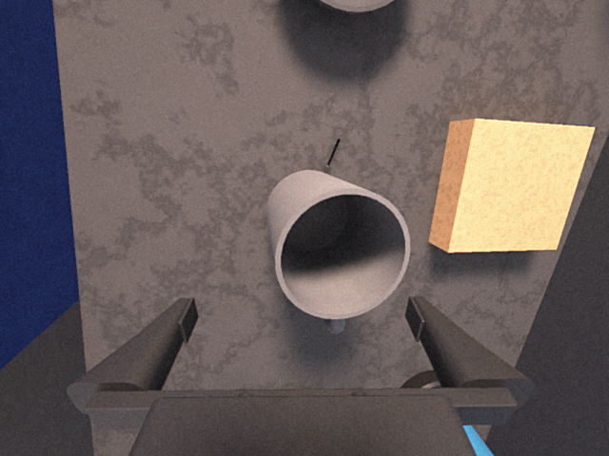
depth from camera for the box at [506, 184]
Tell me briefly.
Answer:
Maybe 25cm.
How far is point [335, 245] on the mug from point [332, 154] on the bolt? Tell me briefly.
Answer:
Estimated: 8.2cm.
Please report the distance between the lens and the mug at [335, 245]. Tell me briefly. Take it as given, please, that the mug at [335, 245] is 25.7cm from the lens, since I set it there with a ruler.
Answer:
25.7cm, going by the figure you gave.
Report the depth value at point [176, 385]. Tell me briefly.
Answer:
That's 28.5cm.
